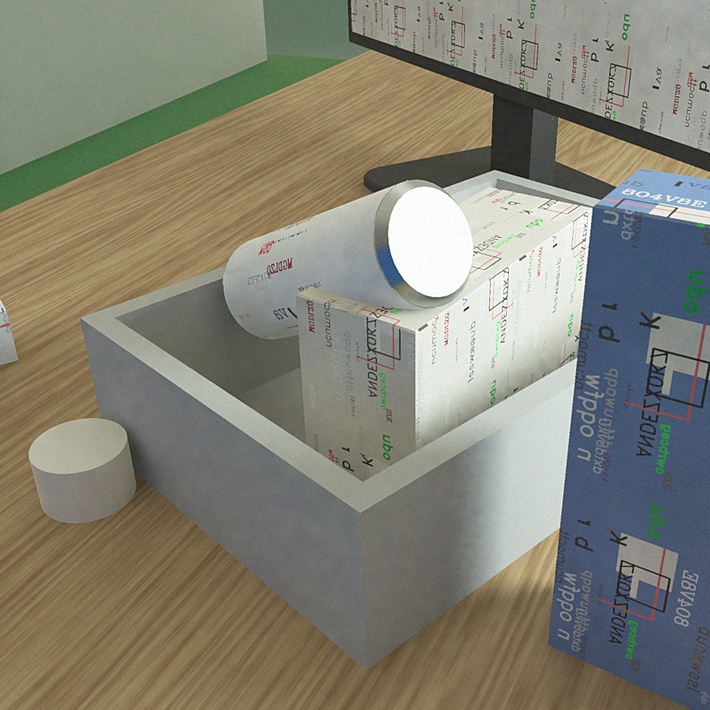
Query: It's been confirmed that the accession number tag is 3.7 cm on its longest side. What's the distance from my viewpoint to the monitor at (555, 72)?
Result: 65.6 cm.
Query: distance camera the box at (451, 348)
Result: 38.6 cm.
